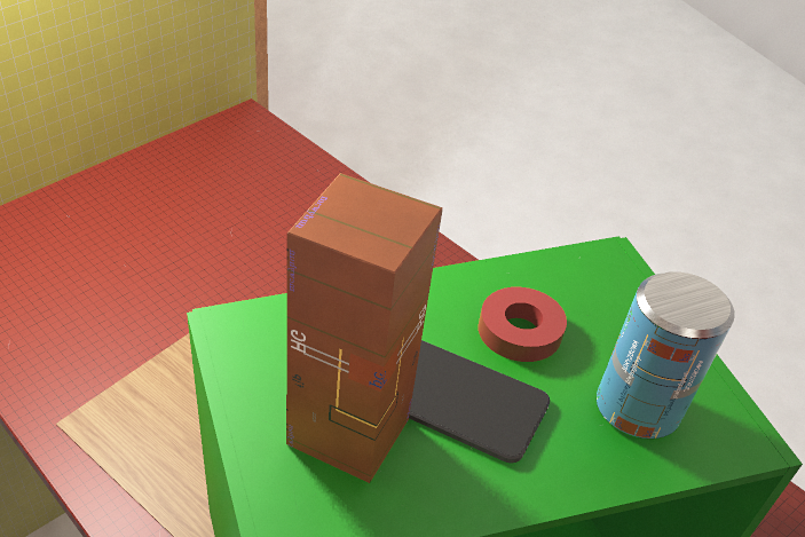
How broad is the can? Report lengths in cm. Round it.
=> Maybe 6 cm.
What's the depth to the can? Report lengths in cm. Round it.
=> Looks like 63 cm.
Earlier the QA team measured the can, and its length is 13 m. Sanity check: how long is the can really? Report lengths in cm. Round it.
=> 13 m can't be right. It looks like about 13 cm.
